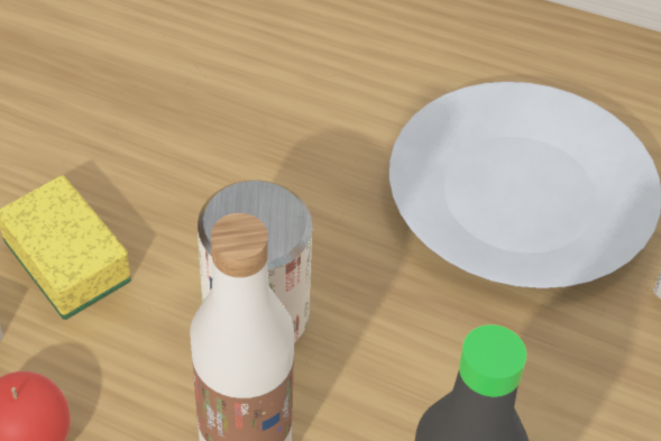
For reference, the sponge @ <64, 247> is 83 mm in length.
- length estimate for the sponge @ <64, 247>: 83 mm
